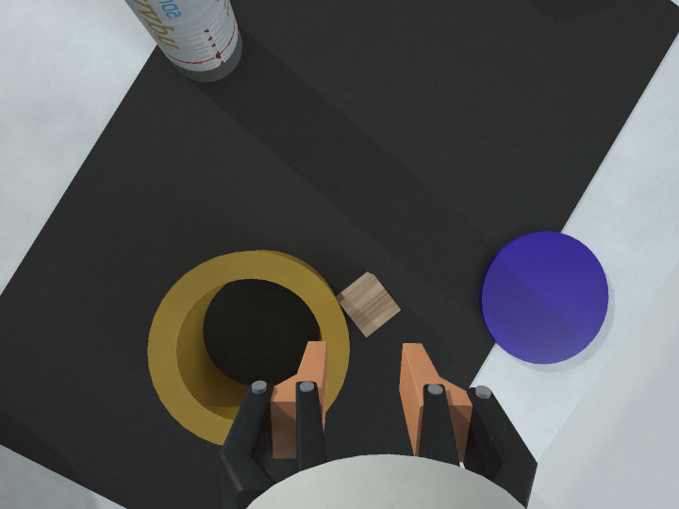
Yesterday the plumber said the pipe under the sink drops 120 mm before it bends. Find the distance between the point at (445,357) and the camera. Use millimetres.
Approximately 252 mm.
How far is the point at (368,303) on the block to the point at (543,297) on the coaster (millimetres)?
Approximately 128 mm.
